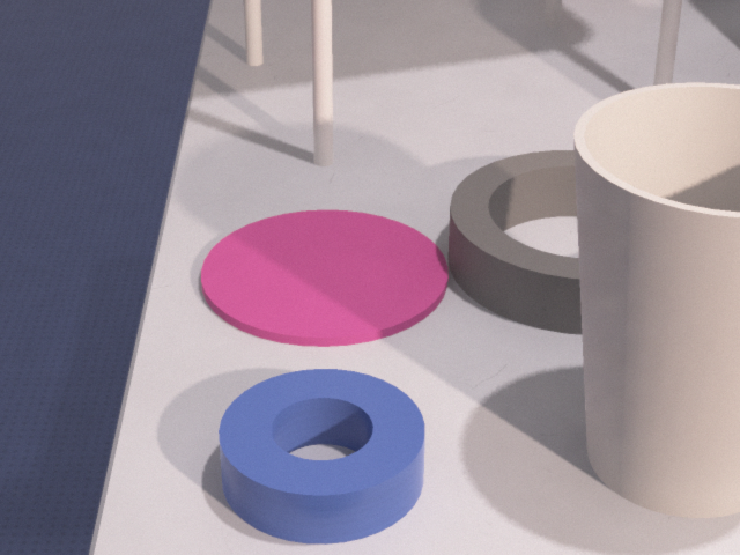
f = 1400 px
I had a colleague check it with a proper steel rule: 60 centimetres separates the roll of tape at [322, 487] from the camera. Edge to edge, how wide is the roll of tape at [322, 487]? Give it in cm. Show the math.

Distance from the camera ≈ 60.0 cm (your figure)
Edges: (221, 456), (423, 456)
Size in pixels = 423 − 221 = 202 px
Actual size = distance from the camera × size in pixels ÷ focal length = 60.0 × 202 ÷ 1400 = 8.7 cm
